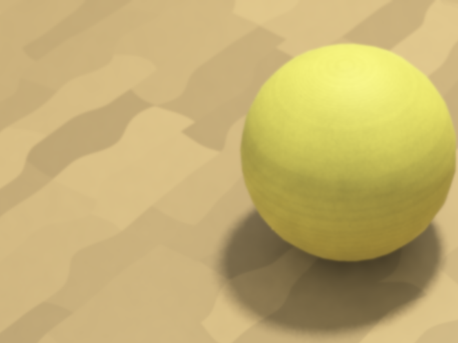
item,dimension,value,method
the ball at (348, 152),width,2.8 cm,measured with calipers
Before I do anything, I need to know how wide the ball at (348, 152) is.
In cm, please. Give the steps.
Physical span = 2.8 cm (as stated)
There's nothing to calculate: the width is 2.8 cm.
